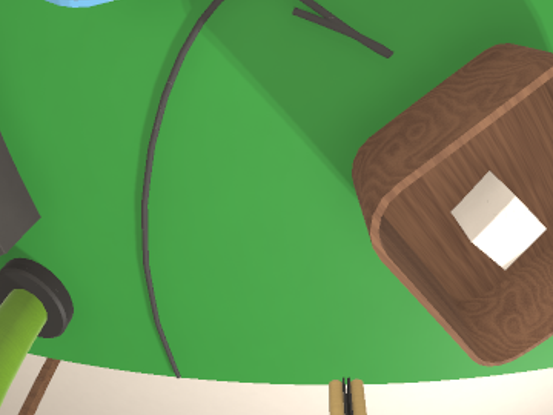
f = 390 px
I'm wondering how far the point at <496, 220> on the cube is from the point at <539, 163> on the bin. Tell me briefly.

Straight line: 7.7 cm.

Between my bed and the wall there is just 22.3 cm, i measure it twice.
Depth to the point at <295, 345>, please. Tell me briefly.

Roughly 35.9 cm from the viewpoint.

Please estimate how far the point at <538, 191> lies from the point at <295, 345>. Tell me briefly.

approx 25.8 cm

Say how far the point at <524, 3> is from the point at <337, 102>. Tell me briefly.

Approximately 15.4 cm.

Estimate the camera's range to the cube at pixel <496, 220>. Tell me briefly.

23.5 cm, roughly.

